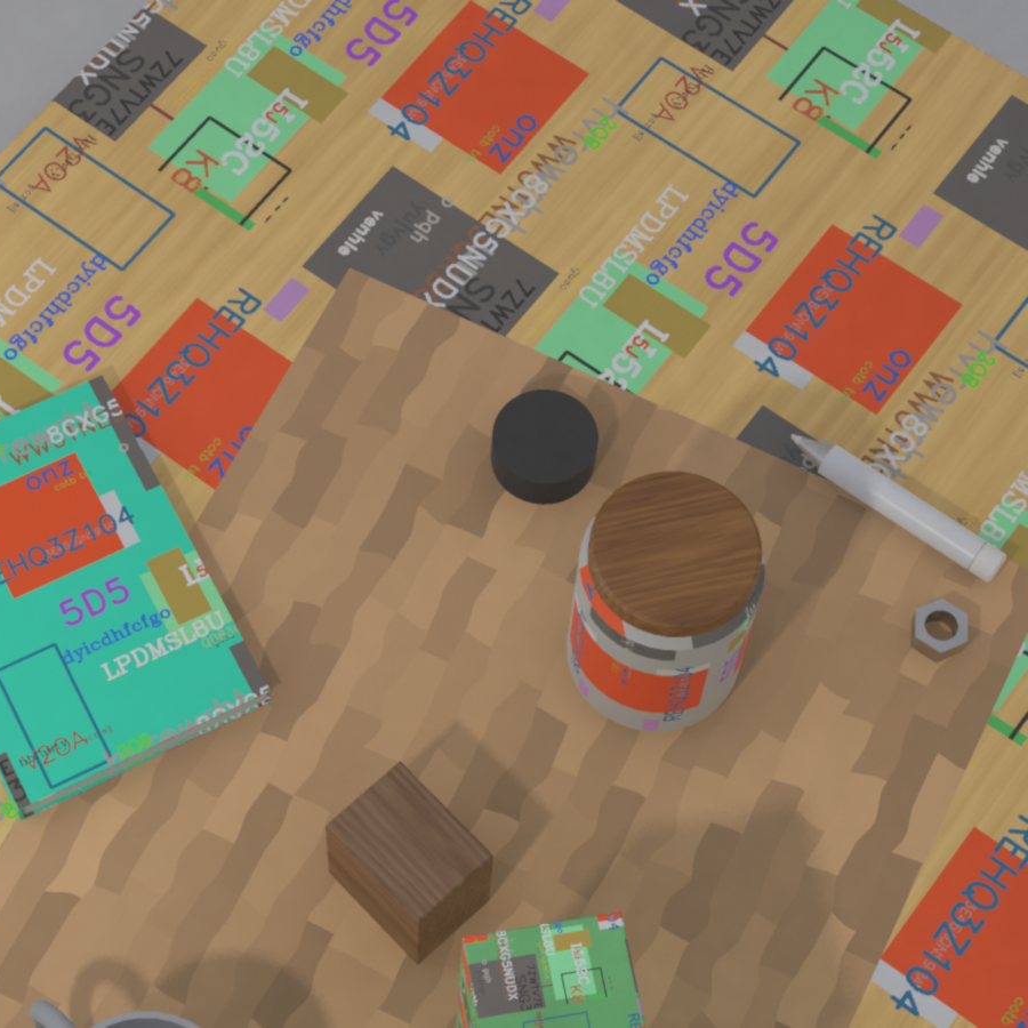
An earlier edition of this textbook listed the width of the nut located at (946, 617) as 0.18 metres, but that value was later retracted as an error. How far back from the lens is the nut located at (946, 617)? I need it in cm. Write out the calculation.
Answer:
Real span ≈ 2.7 cm
Opposite edges: (912, 630), (966, 630)
Apparent span = 966 − 912 = 54 px
Focal length ≈ 2730 px
Depth = focal length × real span / apparent span = 2730 × 2.7 / 54 = 136.5 cm
